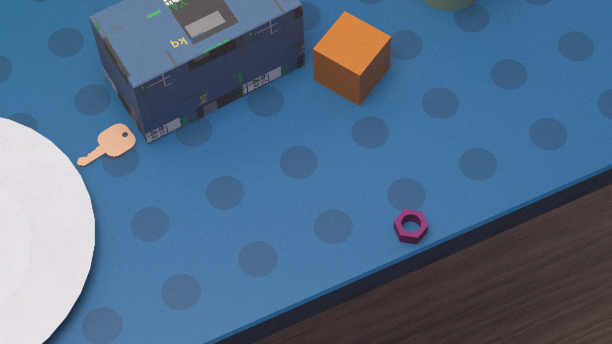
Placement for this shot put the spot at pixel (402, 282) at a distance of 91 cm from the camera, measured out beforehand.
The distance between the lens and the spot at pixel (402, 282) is 91 cm.
